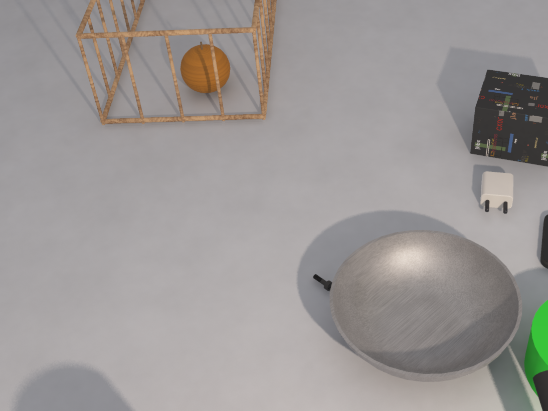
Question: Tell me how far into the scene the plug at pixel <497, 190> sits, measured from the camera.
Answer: 85.7 centimeters

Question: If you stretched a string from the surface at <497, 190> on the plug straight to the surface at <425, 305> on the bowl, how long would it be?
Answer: 16.8 centimeters

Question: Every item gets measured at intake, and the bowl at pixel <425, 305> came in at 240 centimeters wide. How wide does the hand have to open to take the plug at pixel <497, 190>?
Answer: 3.3 centimeters

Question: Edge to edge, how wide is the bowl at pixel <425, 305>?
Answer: 240 centimeters can't be right. It looks like about 16.9 centimeters.

